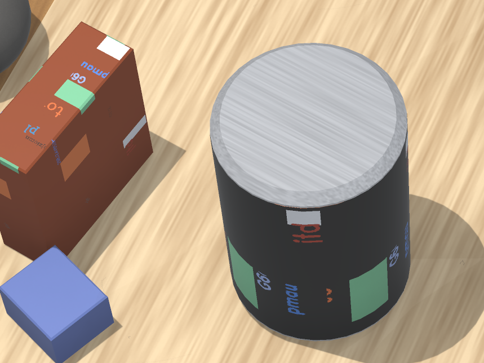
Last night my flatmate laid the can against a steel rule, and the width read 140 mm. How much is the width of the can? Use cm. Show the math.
True span = 14.0 cm (your figure)
So the width is 14.0 cm.
